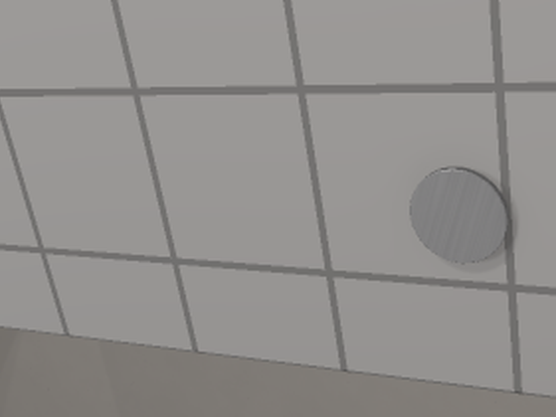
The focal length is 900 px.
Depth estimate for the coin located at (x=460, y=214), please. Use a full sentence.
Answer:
Along the camera's viewing axis, the coin located at (x=460, y=214) is 7.6 in out.
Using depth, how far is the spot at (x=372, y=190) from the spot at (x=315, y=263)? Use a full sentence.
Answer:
Going straight from the spot at (x=372, y=190) to the spot at (x=315, y=263) covers 1 in.
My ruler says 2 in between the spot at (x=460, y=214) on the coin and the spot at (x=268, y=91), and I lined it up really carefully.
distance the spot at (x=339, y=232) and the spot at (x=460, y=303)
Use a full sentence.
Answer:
The segment joining the spot at (x=339, y=232) and the spot at (x=460, y=303) has a length of 1.3 in.
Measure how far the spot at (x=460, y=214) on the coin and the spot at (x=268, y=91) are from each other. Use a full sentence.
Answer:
The vector from the spot at (x=460, y=214) on the coin to the spot at (x=268, y=91) has a length of 2 in.
